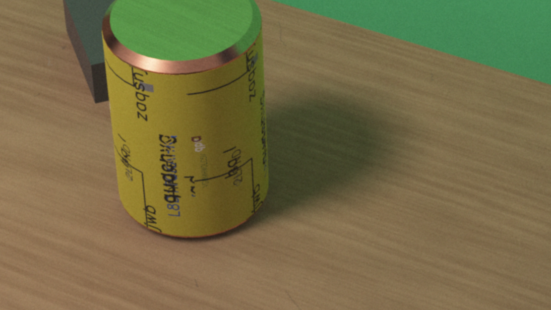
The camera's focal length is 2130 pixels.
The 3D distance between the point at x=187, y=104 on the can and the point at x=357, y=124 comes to 14.6 centimetres.
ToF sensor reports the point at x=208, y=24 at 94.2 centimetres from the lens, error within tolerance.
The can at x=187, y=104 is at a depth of 93.5 centimetres.
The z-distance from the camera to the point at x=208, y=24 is 94.2 centimetres.
